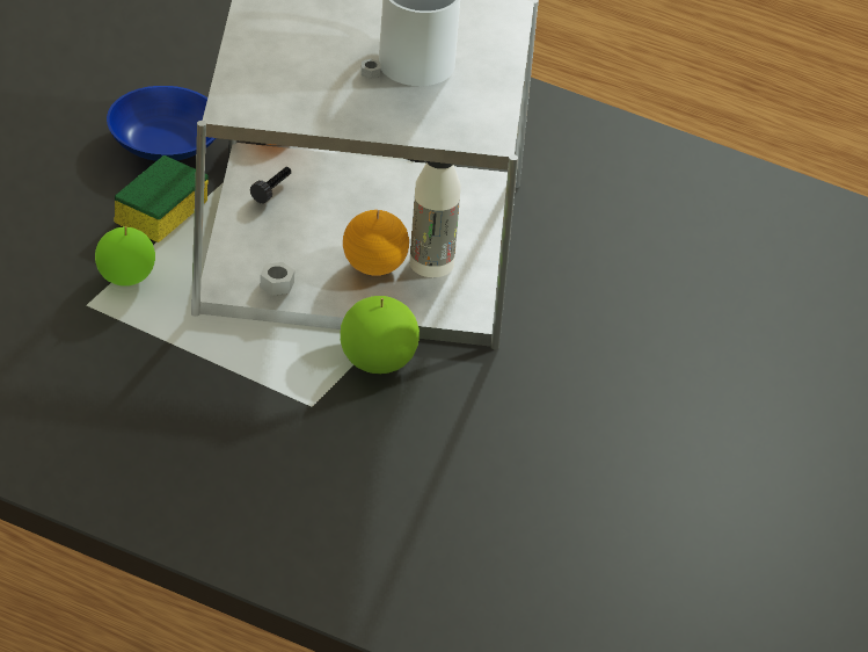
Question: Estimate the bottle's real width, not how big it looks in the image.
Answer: ~0.05 m

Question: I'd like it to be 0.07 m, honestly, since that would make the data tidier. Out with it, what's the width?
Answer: ~0.05 m

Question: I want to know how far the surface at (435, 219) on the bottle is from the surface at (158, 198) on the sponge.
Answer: ~0.31 m

